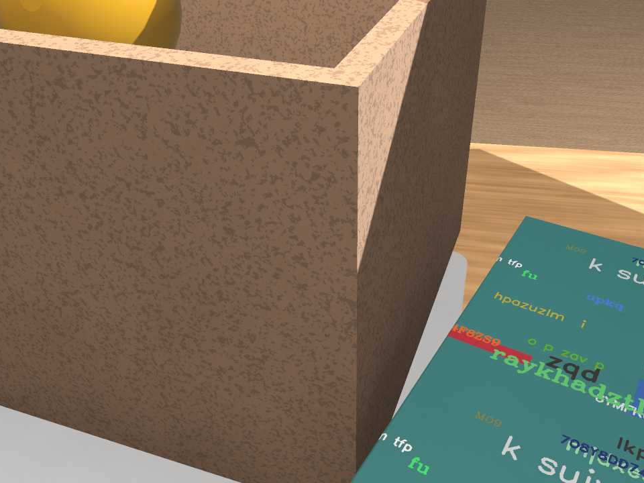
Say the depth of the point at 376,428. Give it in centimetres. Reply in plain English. The scene depth at the point at 376,428 is 25.6 cm.
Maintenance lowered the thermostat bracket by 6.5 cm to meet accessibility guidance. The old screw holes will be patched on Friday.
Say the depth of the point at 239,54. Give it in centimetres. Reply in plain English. The distance from the camera to the point at 239,54 is 37.8 cm.
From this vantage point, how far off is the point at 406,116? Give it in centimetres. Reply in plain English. Relative to the camera, the point at 406,116 sits at a depth of 20.5 cm.
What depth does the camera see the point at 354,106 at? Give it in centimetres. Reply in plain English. The point at 354,106 is at a depth of 15.5 cm.
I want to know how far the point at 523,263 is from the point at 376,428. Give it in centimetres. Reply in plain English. As the crow flies, the point at 523,263 to the point at 376,428 is 9.6 cm.
